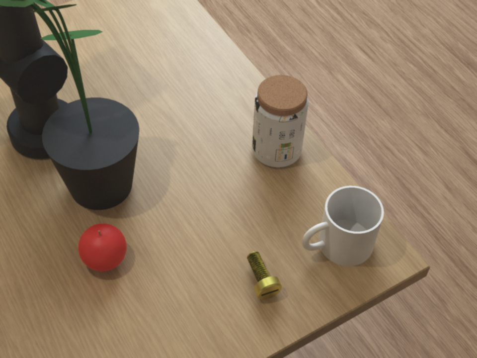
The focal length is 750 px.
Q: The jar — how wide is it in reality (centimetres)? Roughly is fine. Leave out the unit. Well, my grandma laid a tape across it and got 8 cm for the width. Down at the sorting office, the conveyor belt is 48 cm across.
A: 8
